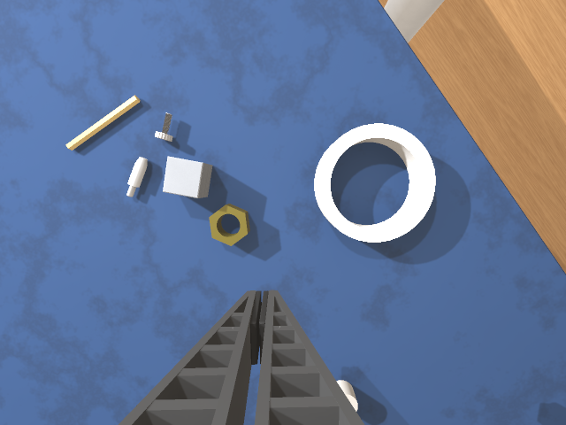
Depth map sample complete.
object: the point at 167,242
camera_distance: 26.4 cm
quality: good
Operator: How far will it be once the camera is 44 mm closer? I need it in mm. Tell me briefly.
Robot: That would be 220 mm.
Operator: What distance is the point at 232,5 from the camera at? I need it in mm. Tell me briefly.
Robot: It's 242 mm away.
